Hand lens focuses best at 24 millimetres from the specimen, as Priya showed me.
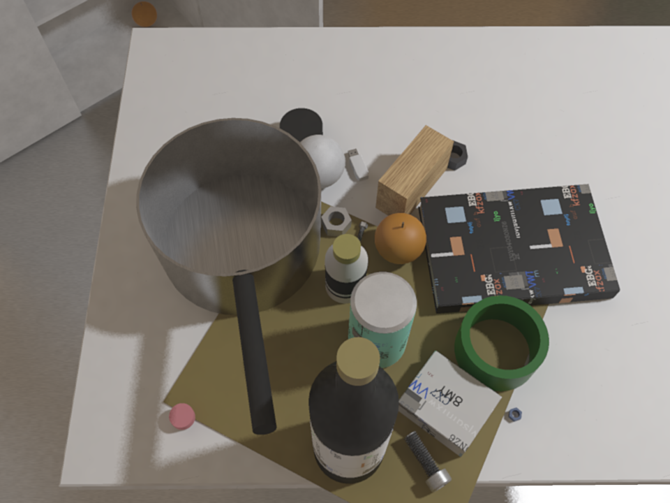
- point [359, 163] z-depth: 917 millimetres
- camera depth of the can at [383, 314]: 701 millimetres
